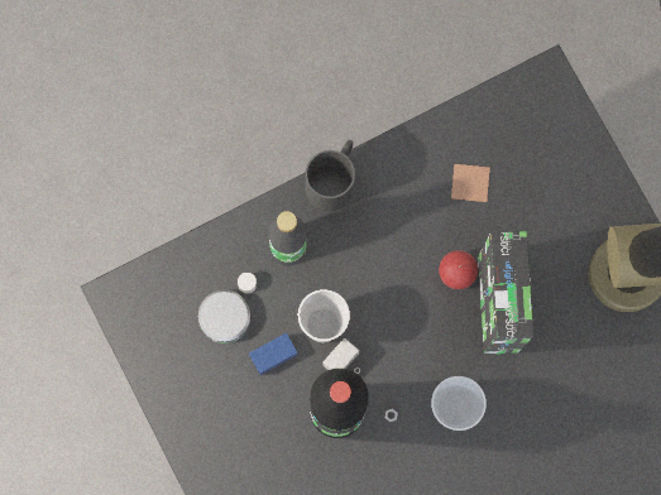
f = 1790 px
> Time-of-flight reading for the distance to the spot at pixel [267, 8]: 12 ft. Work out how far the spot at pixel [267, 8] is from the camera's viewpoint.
12 ft
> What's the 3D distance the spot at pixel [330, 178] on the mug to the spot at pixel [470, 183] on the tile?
Around 0.8 ft
